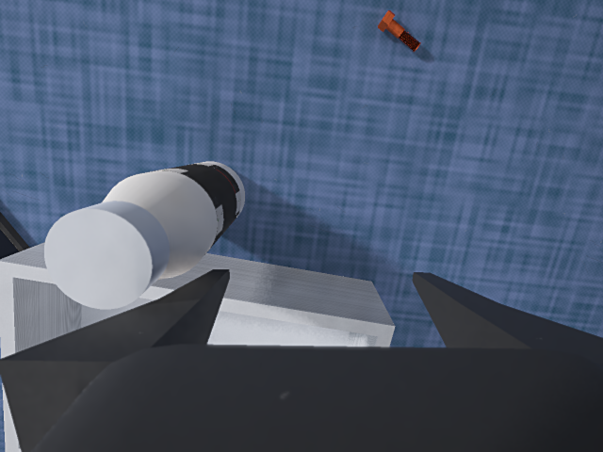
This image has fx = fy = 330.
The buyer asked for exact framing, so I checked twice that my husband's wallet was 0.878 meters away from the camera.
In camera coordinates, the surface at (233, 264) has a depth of 0.211 meters.
